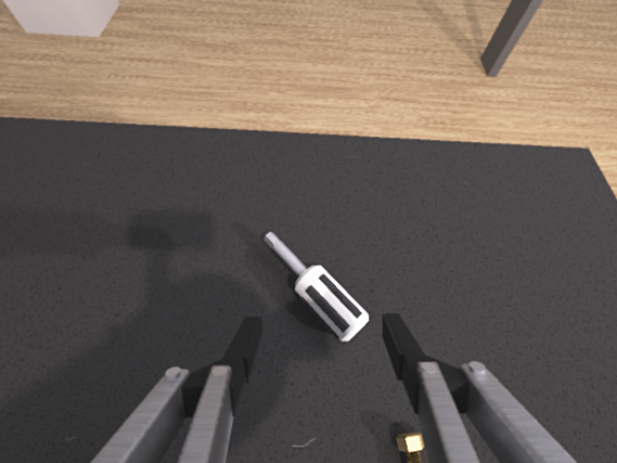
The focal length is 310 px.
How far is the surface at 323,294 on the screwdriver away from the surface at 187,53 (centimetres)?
164.3 centimetres
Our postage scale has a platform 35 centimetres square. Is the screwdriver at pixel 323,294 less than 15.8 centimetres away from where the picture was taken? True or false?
false
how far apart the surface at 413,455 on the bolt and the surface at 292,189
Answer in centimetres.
19.5 centimetres
